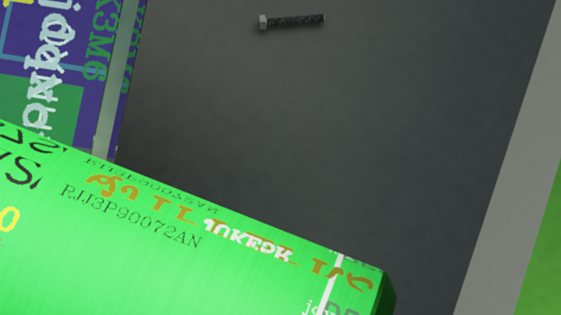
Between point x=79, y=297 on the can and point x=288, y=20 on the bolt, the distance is 19.1 cm.
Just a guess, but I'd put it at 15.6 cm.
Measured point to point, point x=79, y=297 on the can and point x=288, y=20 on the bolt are 19.1 cm apart.
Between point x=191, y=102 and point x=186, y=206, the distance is 14.1 cm.
